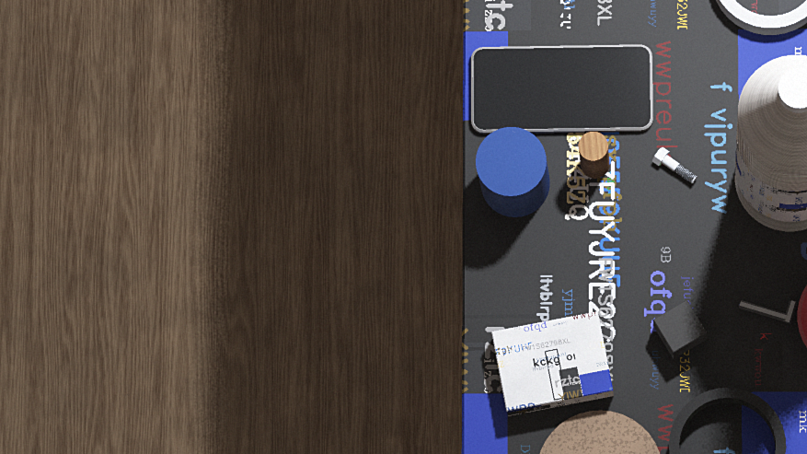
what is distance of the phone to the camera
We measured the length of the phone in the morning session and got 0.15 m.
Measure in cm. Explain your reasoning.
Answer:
Physical size ≈ 15.0 cm (given)
Endpoints: (472, 90), (652, 87)
Size in pixels = √((652 - 472)² + (90 - 87)²) = 180 px
Focal length ≈ 4150 px
Distance from the camera = focal length · physical size / size in pixels = 4150 · 15.0 / 180 = 345.8 cm
